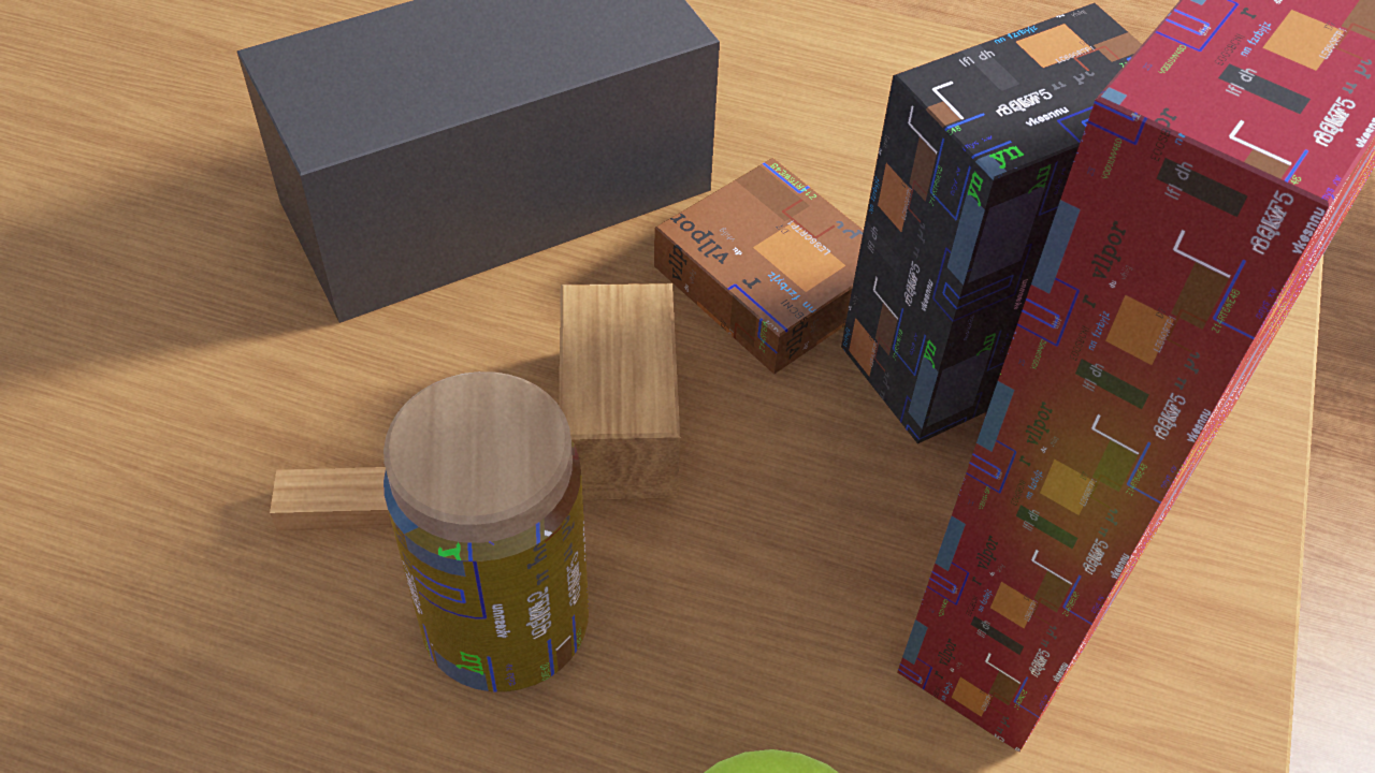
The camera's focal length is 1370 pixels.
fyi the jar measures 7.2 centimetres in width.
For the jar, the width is 7.2 centimetres.
